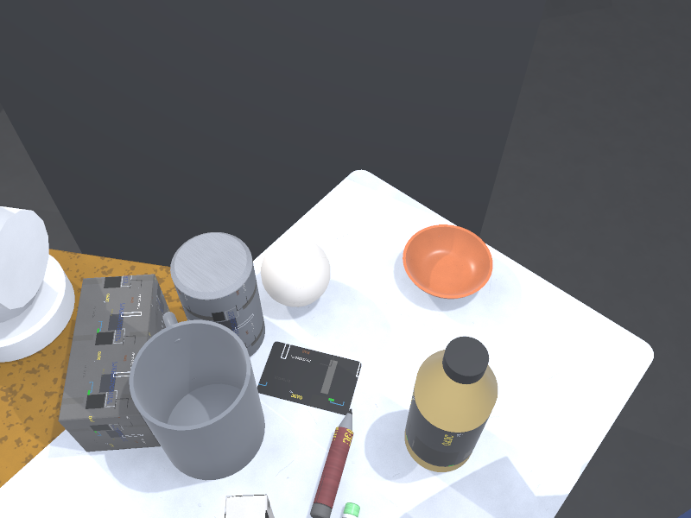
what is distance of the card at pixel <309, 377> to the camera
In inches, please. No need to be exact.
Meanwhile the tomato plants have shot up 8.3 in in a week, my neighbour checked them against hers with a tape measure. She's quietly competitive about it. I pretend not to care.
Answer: Approximately 24 in.
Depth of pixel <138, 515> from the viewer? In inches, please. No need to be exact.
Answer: Approximately 21 in.
